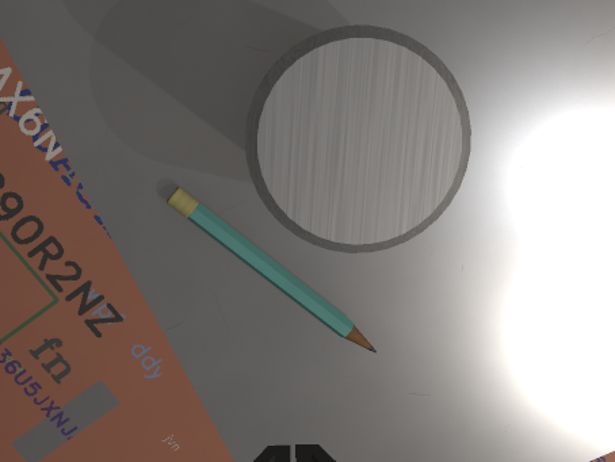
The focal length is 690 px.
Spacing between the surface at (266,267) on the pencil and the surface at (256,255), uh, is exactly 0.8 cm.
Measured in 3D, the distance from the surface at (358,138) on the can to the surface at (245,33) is 13.1 cm.
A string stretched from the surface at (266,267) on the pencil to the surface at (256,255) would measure 0.8 cm.
